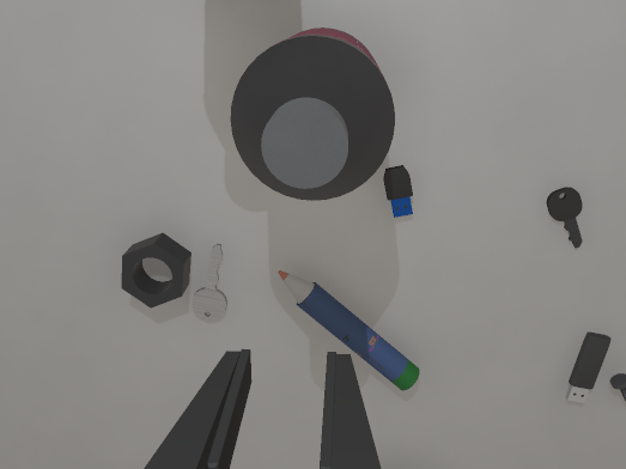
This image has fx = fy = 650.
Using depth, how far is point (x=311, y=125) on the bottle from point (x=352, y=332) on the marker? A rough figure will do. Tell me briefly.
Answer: approx 22 cm
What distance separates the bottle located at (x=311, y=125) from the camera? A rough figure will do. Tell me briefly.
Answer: About 22 cm.
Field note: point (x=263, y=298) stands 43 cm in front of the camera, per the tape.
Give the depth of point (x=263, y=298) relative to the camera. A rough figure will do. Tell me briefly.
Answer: Depth: 43 cm.
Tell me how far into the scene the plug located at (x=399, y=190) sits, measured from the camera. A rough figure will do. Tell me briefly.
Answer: 39 cm from the camera.
